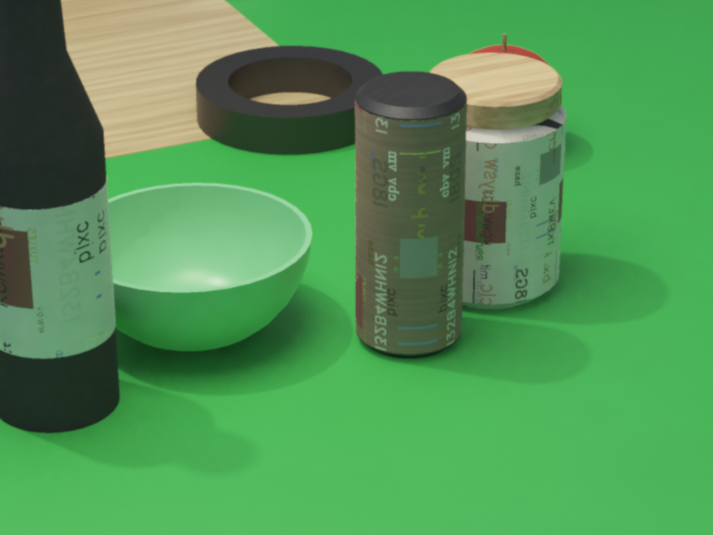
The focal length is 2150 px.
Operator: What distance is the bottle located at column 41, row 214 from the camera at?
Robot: Close to 94.6 centimetres.
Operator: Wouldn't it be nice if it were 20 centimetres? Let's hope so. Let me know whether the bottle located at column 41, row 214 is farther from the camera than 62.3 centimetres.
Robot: Yes
